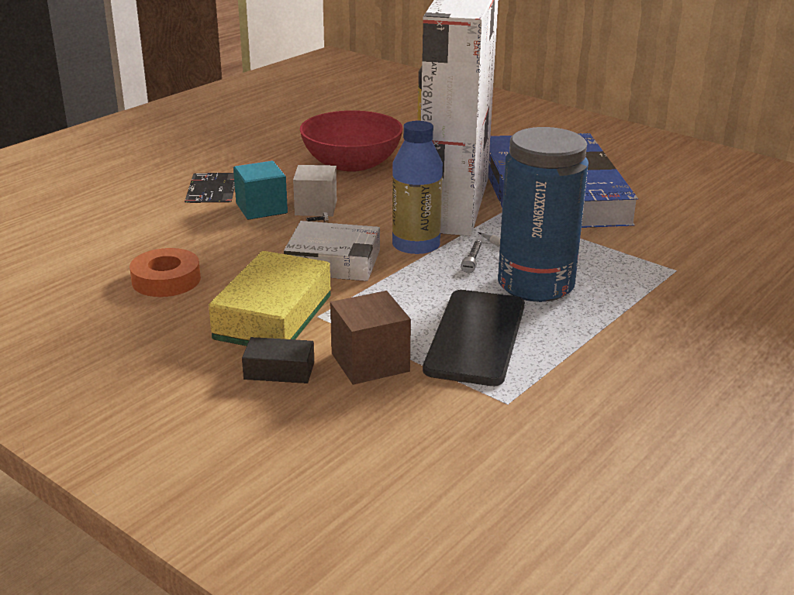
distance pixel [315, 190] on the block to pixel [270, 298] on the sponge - 25 cm
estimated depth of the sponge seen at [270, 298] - 91 cm
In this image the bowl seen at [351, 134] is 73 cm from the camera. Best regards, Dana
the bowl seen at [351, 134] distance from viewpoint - 73 cm
